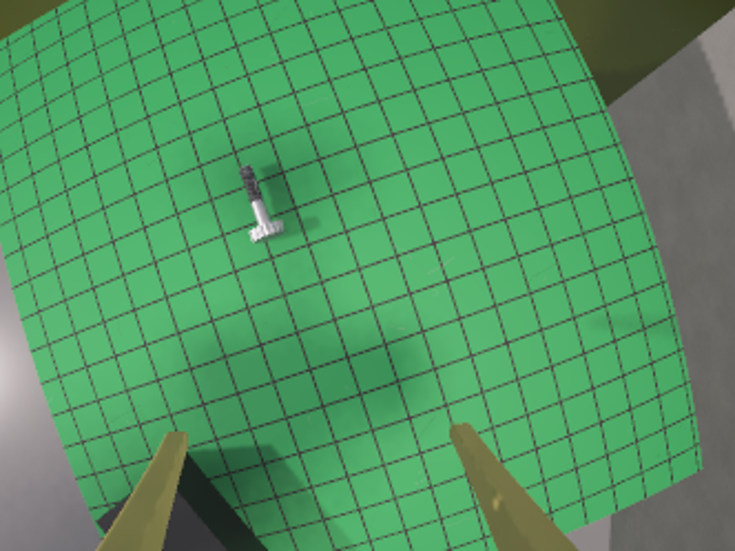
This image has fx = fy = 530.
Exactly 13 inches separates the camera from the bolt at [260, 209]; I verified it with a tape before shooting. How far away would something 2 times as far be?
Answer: That comes to 26 inches.
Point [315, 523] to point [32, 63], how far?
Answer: It comes to 17 inches.
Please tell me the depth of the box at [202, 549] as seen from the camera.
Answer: That's 11 inches.
